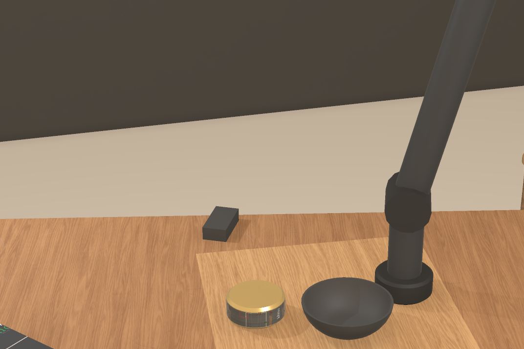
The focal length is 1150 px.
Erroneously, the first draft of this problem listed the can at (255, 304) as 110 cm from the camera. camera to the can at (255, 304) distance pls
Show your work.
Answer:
True span ≈ 8.3 cm
Edges: (226, 304), (285, 304)
Span in pixels = 285 - 226 = 59 px
Depth = focal length · true span / span in pixels = 1150 · 8.3 / 59 = 161.8 cm
